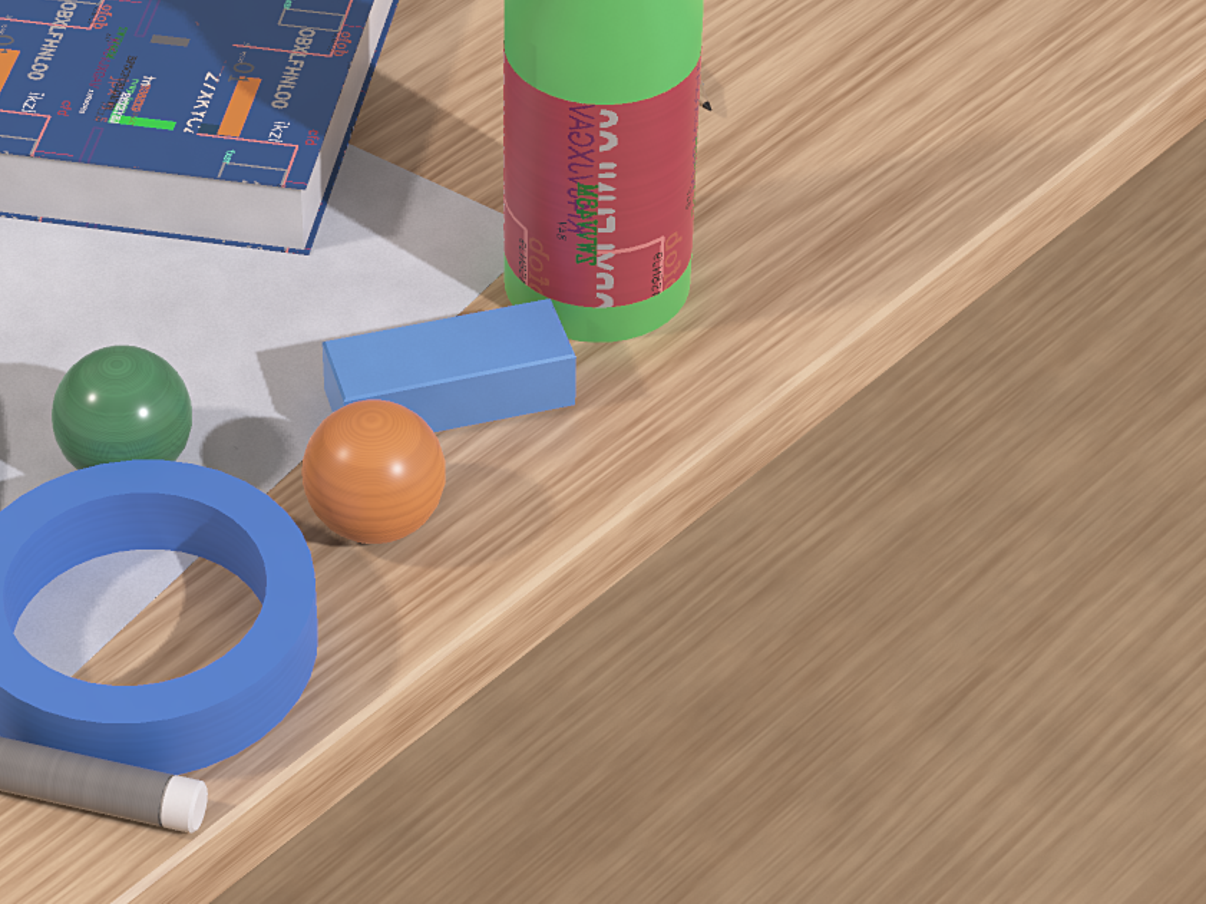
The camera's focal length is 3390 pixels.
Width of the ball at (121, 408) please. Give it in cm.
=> 4.1 centimetres
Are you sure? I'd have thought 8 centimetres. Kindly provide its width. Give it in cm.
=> 4.1 centimetres
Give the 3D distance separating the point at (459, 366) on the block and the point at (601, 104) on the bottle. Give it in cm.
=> 9.3 centimetres
